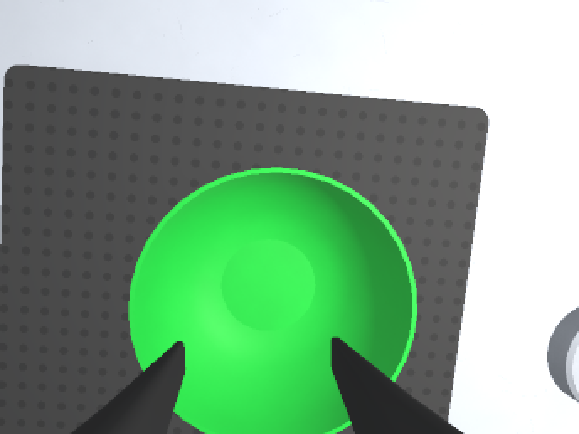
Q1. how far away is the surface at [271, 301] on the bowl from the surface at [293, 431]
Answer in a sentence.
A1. Between the surface at [271, 301] on the bowl and the surface at [293, 431], the distance is 90 mm.

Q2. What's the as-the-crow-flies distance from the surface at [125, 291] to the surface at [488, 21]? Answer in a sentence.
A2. The Euclidean distance from the surface at [125, 291] to the surface at [488, 21] measures 350 mm.

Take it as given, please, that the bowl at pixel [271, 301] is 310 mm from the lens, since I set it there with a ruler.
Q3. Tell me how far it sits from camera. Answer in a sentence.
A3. The bowl at pixel [271, 301] has a depth from the camera of 310 mm.

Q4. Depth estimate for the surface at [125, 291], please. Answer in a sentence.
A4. The distance between the lens and the surface at [125, 291] is 299 mm.

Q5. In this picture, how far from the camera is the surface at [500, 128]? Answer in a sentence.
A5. Seen from the camera, the surface at [500, 128] lies at a depth of 323 mm.

